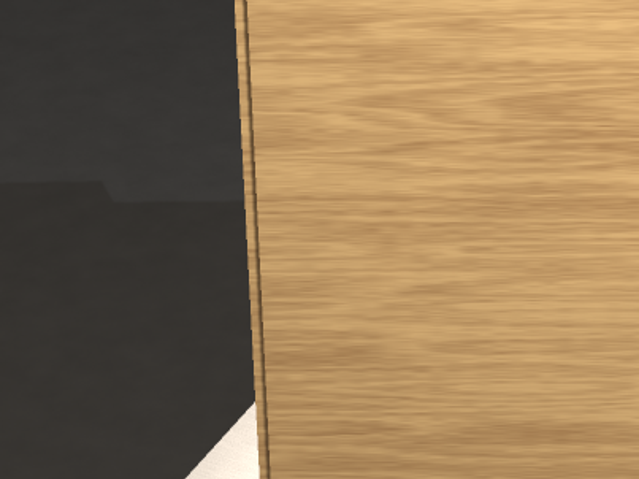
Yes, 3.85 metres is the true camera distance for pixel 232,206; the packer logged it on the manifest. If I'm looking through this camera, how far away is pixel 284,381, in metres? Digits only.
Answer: 1.59
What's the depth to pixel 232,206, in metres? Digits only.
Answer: 3.85
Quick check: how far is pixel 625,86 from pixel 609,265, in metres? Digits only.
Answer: 0.13
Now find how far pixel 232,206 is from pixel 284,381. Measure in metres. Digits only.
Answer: 2.27
